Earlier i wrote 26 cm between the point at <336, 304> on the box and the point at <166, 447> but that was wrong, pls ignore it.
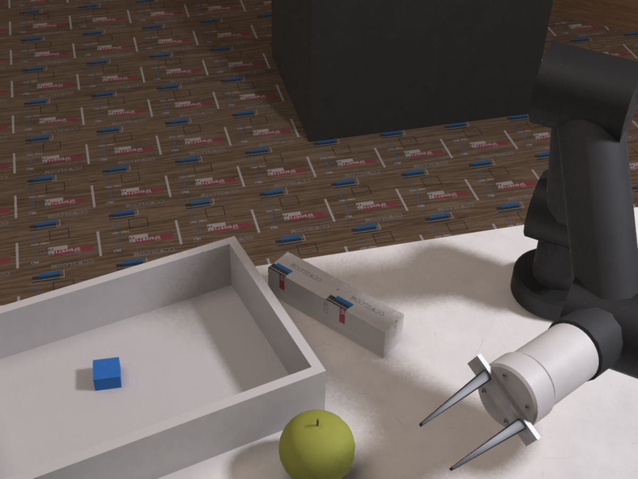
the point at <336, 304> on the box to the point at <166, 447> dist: 29 cm
